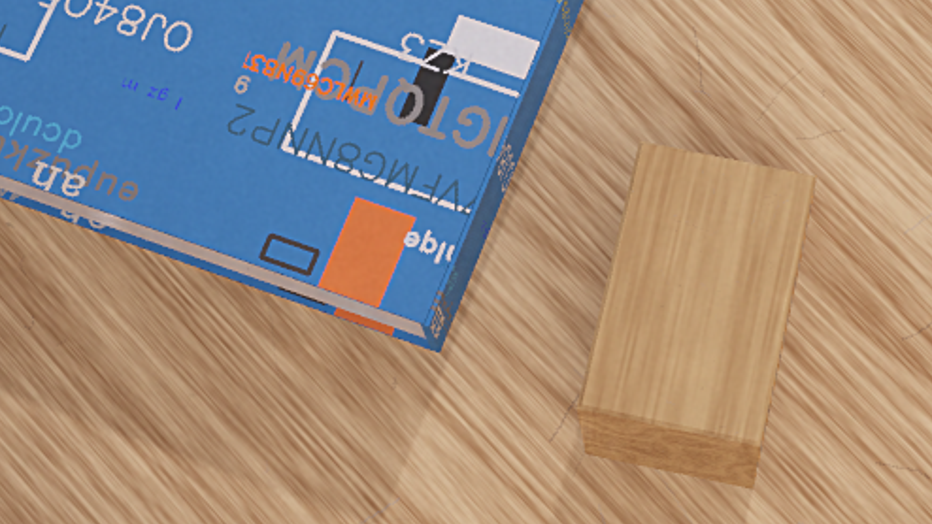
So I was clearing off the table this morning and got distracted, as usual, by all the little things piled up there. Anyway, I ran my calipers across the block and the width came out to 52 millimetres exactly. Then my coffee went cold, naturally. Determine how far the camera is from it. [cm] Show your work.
True span = 5.2 cm (given)
Endpoints: (604, 295), (785, 333)
Span in the image = √((785 - 604)² + (333 - 295)²) = 185 px
Focal length ≈ 2160 px
Depth = focal length · true span / span in the image = 2160 · 5.2 / 185 = 60.7 cm
